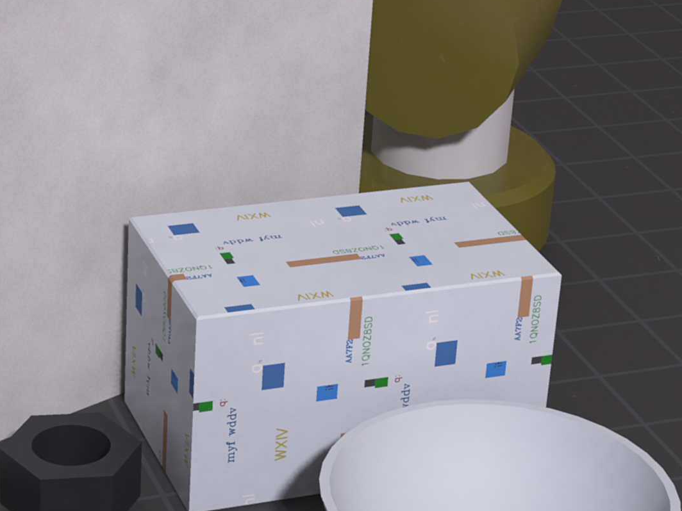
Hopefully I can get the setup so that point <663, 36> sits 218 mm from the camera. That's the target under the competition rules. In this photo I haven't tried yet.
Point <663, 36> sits 1129 mm from the camera.
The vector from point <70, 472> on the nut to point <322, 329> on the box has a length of 89 mm.
